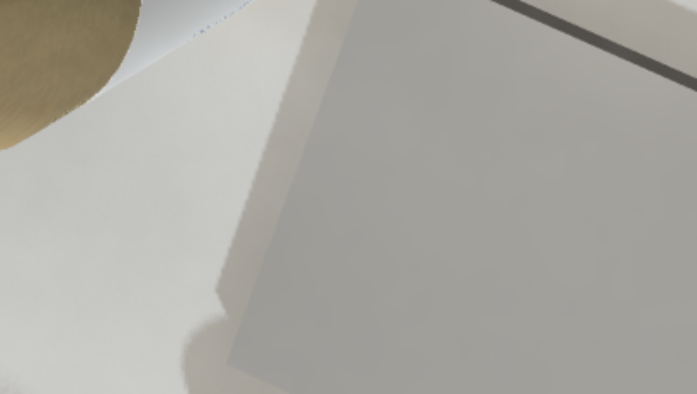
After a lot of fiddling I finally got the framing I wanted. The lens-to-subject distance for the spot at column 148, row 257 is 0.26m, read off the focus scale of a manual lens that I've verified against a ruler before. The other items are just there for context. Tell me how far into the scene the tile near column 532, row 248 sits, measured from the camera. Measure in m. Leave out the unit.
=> 0.226
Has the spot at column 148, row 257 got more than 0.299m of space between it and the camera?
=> no
